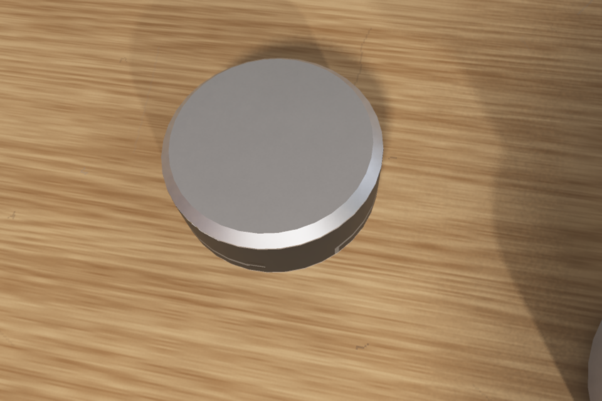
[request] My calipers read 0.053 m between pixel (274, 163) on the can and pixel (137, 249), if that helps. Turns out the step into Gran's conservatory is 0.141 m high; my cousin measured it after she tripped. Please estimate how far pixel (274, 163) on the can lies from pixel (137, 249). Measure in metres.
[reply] 0.053 m
